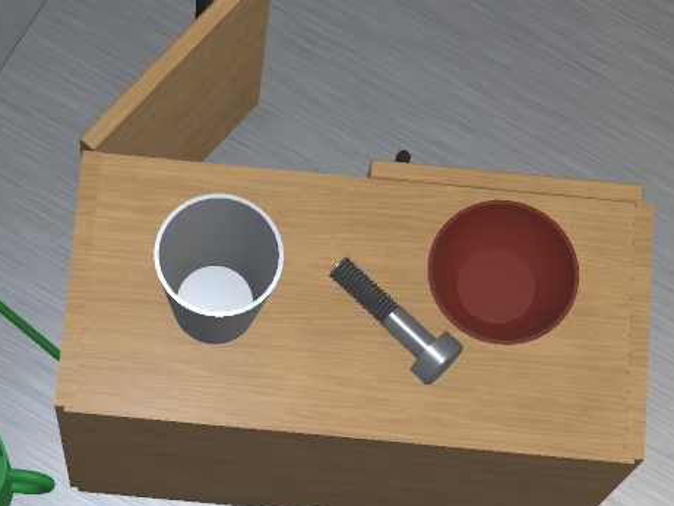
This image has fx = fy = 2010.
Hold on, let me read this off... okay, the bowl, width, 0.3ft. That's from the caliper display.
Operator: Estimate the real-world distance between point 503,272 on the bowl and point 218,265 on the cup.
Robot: 0.6ft
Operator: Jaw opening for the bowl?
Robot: 0.3ft
